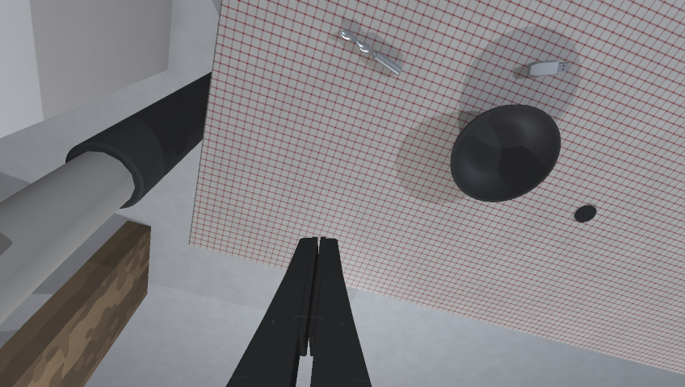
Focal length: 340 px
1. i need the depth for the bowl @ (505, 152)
approximately 391 mm
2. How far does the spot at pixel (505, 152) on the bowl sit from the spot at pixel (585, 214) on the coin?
approximately 149 mm
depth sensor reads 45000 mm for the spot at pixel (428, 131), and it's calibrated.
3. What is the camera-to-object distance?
It looks closer to 385 mm, so I'd double-check that 45000 mm.
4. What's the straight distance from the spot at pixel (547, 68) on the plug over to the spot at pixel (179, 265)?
approximately 1510 mm
